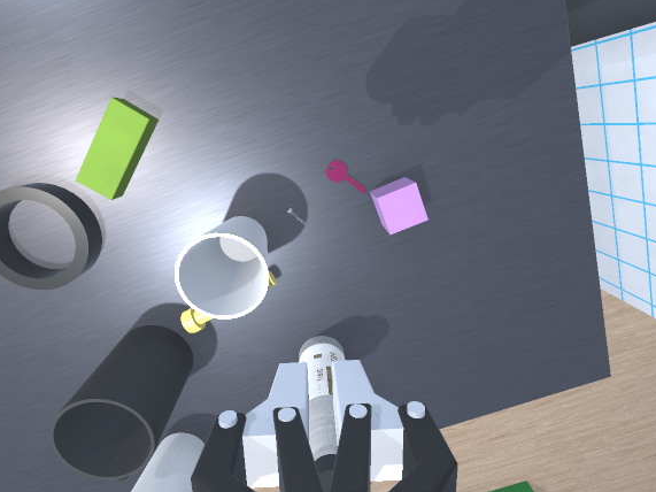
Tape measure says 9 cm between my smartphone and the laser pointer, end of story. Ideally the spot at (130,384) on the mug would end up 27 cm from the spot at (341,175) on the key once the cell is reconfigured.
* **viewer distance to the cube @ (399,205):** 33 cm
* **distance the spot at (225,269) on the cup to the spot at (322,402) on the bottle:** 15 cm
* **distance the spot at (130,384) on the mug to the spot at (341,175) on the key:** 26 cm
